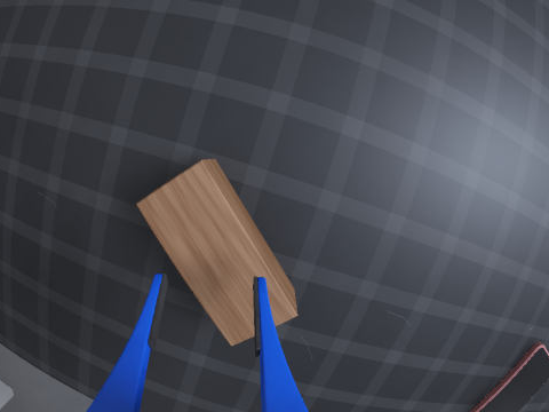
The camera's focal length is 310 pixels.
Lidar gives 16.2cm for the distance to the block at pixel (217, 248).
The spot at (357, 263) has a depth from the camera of 20.4cm.
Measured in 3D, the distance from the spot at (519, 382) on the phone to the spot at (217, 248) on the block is 33.8cm.
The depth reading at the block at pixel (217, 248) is 16.2cm.
